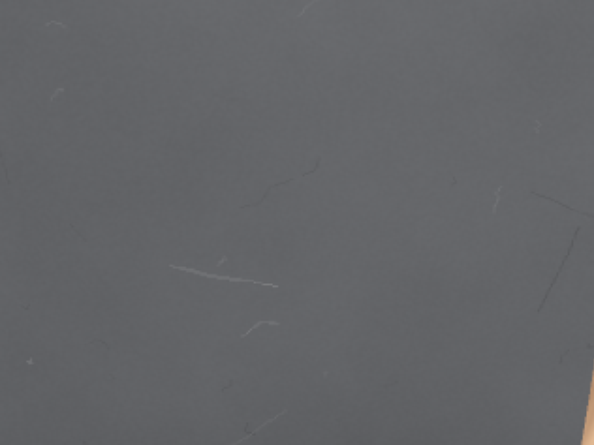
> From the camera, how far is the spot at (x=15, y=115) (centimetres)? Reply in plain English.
About 27.7 cm.
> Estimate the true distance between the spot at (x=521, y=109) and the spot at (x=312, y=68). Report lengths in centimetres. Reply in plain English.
roughly 3.2 cm
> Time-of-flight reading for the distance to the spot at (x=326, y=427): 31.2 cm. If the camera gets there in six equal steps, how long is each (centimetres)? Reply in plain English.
Going by the figure you gave, it's 5.2 cm.
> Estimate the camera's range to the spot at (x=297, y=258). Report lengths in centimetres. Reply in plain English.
It's 29.3 cm away.
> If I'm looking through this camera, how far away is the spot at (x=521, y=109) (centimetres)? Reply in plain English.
28.1 cm from the camera.
